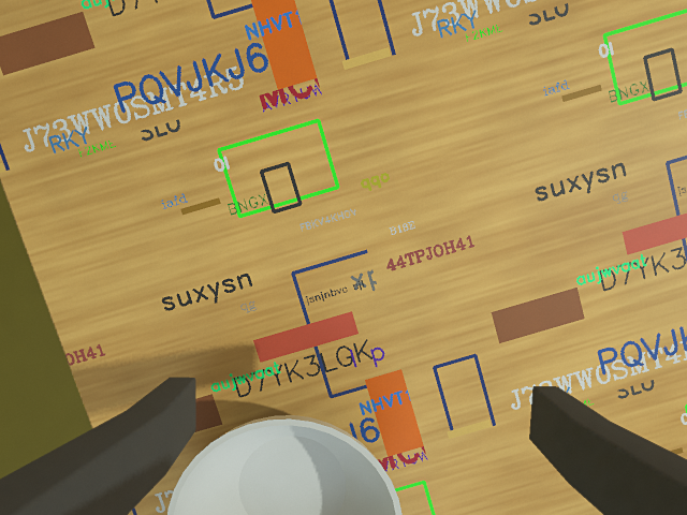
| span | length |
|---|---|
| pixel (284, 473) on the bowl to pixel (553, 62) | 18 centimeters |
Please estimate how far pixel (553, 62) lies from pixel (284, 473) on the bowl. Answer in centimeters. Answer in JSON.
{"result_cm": 18}
